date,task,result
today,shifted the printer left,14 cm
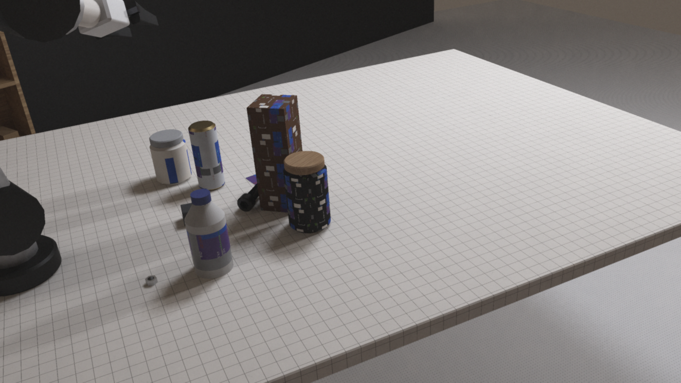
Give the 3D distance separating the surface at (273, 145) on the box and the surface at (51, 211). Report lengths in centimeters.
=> 48.1 cm
